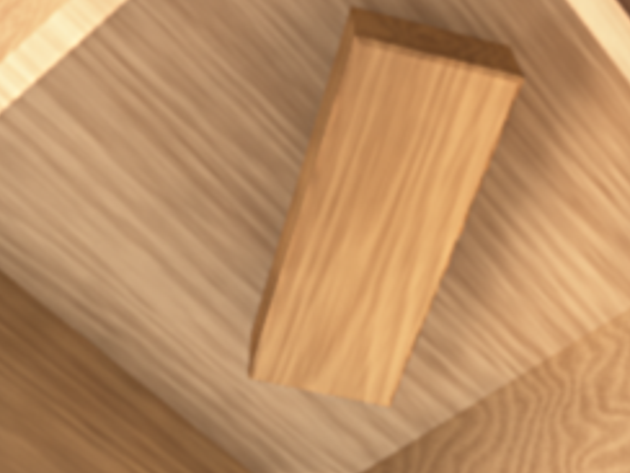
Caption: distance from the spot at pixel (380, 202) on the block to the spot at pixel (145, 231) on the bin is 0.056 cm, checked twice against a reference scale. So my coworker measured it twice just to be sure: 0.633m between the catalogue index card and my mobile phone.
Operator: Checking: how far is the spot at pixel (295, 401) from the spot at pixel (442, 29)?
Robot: approximately 0.102m
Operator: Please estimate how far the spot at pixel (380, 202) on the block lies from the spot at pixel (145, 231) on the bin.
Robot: About 0.056m, going by the photo. Is 0.056 cm a typo?
